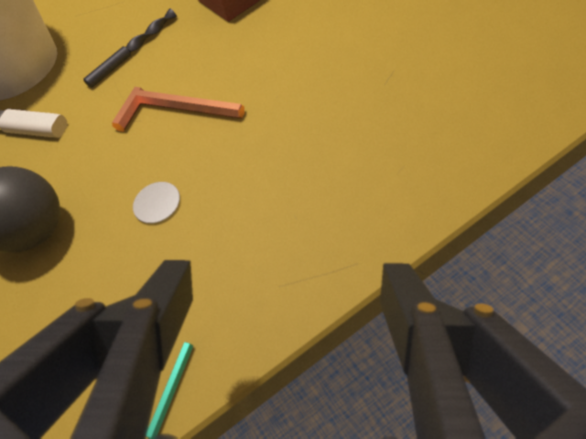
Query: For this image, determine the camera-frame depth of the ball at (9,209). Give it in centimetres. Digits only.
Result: 21.4
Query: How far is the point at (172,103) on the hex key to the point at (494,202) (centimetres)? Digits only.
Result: 18.4
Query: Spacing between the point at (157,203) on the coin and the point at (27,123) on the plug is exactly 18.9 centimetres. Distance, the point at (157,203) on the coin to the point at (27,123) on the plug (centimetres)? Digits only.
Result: 18.9
